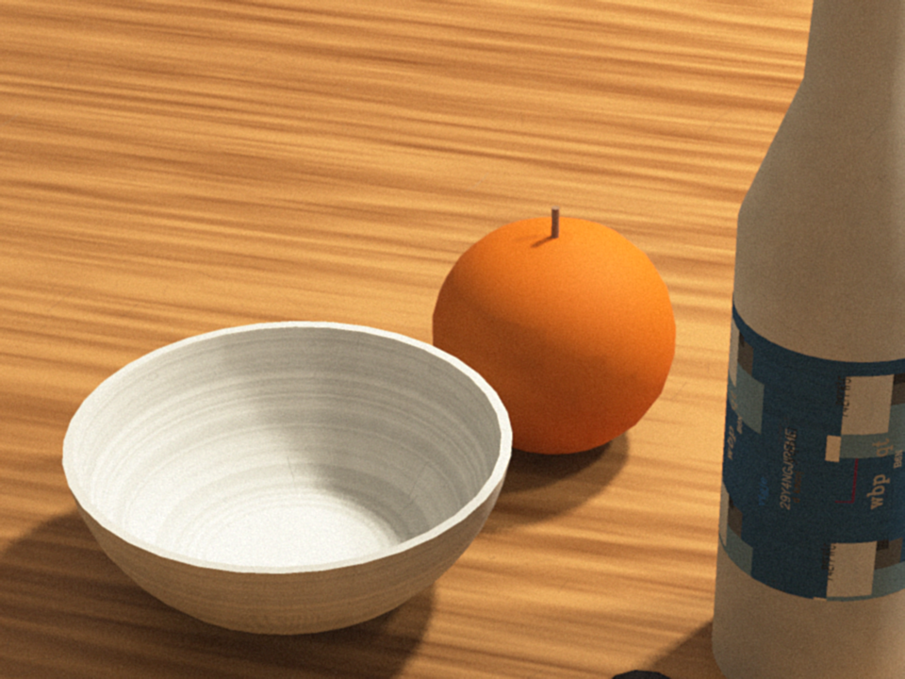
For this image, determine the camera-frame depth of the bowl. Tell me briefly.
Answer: That's 773 millimetres.
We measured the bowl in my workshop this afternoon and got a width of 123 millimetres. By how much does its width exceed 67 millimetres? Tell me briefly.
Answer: It works out to 56 millimetres.
